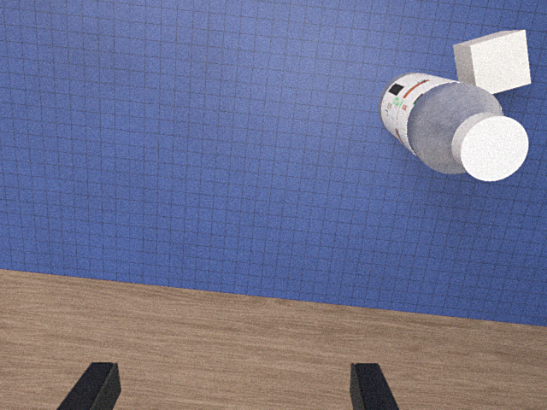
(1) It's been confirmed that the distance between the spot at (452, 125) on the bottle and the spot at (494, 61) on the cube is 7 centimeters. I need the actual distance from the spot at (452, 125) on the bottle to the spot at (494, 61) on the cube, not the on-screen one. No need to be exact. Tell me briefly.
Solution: Based on your figure, 7 centimeters.
